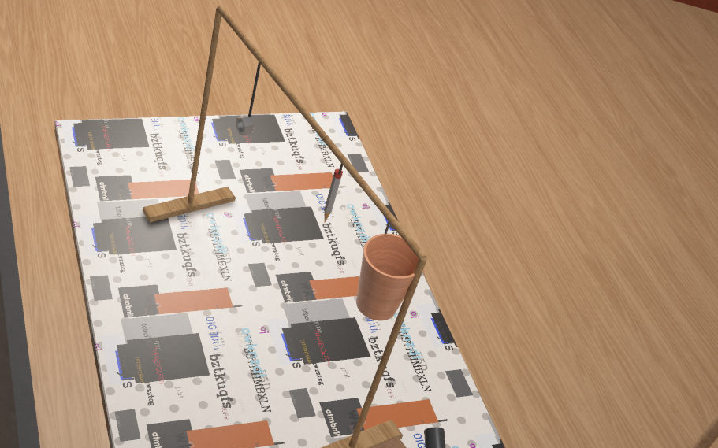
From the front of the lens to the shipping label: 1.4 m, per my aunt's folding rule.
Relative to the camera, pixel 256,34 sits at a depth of 3.41 m.
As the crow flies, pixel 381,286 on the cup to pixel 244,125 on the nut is 0.38 m.
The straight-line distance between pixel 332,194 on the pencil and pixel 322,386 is 0.35 m.
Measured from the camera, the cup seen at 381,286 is 1.23 m away.
